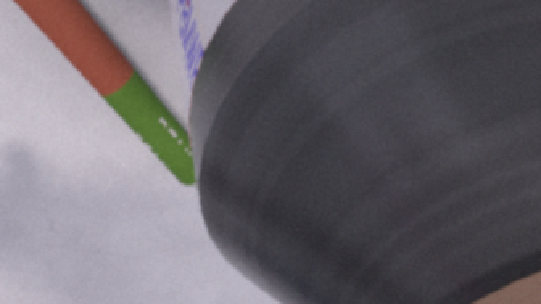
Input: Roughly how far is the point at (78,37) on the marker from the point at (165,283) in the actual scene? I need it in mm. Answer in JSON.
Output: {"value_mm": 119}
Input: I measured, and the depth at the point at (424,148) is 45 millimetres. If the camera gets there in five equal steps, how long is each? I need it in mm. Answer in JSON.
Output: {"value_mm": 9}
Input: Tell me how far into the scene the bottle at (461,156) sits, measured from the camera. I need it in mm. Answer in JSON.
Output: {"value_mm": 44}
